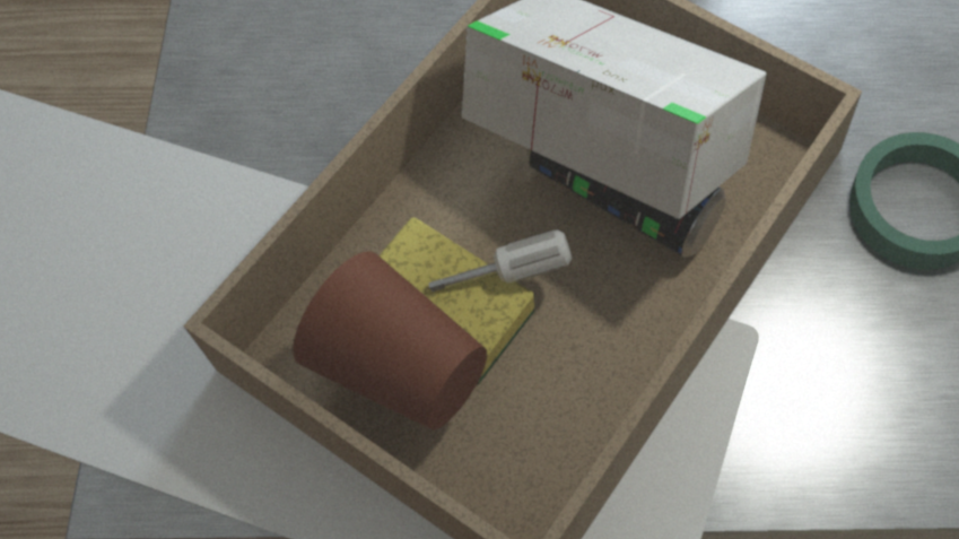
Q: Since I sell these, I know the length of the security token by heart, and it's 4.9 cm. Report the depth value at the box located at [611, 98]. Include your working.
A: Real size ≈ 19.3 cm
Edge pixels: (466, 45), (748, 155)
Apparent size = √((748 − 466)² + (155 − 45)²) = 303 px
Focal length ≈ 1200 px
Depth = focal length × real size ÷ apparent size = 1200 × 19.3 ÷ 303 = 76.4 cm
